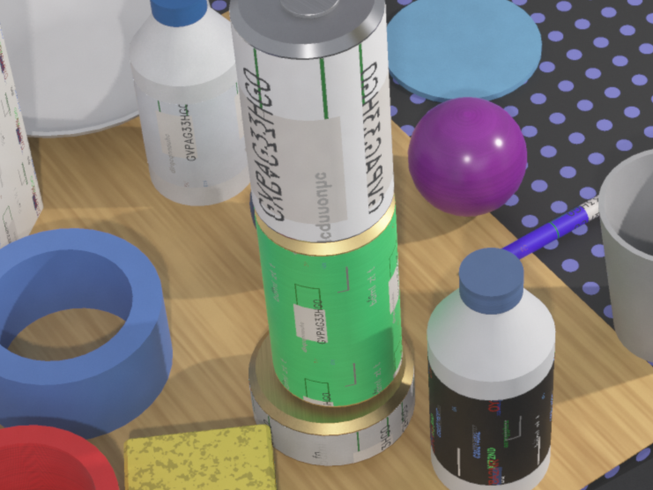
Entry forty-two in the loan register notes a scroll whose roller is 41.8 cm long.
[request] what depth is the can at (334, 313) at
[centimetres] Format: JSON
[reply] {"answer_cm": 97.1}
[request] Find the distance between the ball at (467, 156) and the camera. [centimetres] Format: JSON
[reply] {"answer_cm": 111.2}
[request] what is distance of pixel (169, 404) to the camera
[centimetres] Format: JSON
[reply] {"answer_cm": 108.2}
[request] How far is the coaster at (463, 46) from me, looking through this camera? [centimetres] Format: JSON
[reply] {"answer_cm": 125}
